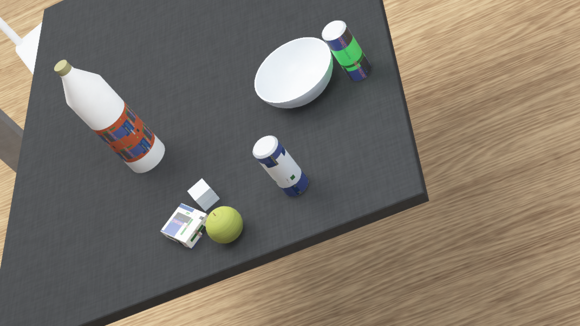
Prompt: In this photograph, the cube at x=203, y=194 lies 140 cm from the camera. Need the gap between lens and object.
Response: 140 cm

